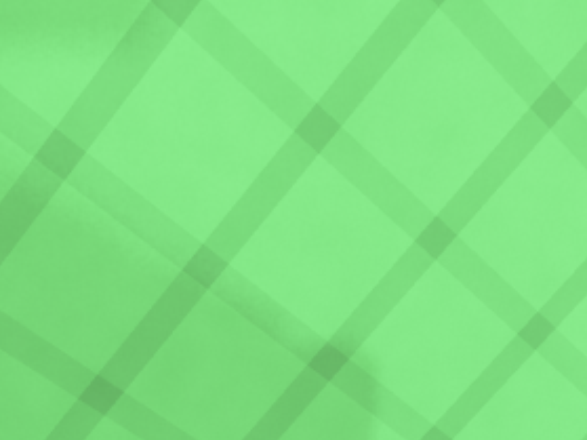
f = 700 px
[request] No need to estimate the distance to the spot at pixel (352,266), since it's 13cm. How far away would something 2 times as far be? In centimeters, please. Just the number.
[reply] 26
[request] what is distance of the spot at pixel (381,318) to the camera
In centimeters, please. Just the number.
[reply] 13
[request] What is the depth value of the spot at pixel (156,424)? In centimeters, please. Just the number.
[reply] 13
